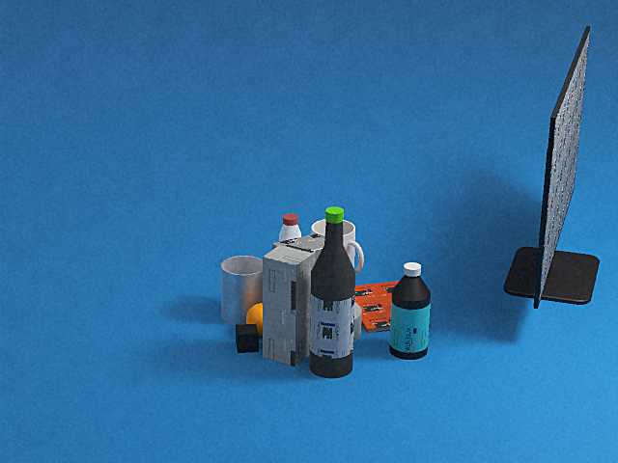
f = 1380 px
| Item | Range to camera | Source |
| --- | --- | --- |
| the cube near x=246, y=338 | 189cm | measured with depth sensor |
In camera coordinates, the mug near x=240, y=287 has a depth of 194cm.
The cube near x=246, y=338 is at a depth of 189cm.
